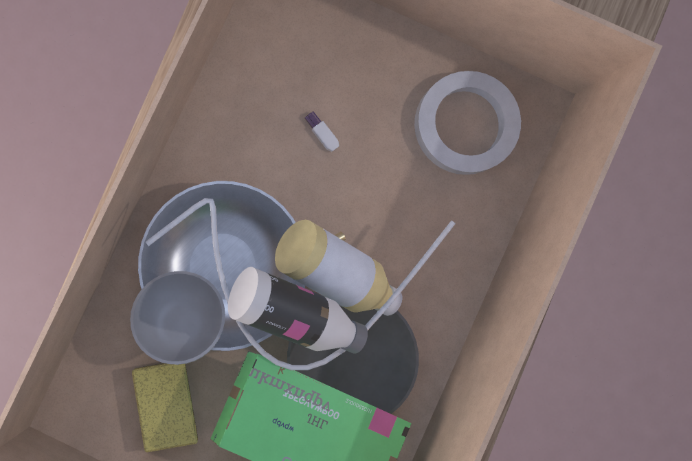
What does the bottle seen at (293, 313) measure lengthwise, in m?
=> Somewhere around 0.144 metres.
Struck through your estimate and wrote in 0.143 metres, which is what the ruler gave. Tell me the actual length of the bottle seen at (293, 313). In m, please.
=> It's 0.143 metres long.
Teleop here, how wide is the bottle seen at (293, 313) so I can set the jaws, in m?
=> 0.05 metres wide.
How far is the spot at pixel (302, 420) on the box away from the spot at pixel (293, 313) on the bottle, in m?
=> Straight line: 0.13 metres.
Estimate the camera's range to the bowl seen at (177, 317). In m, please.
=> 1.098 metres.
